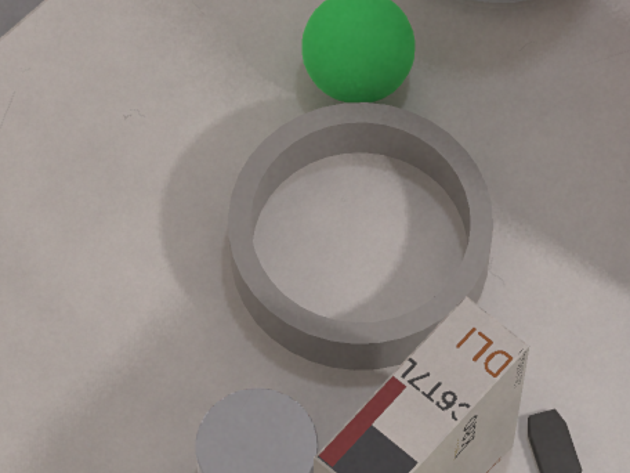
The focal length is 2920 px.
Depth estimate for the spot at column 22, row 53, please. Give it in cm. Around 106.1cm.
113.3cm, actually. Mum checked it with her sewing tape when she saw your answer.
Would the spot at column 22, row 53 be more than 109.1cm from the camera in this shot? Yes.
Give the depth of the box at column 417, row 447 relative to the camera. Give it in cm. Around 96.1cm.
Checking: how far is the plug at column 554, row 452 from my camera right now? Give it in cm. Around 105.8cm.
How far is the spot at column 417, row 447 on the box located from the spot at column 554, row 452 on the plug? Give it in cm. Around 11.1cm.
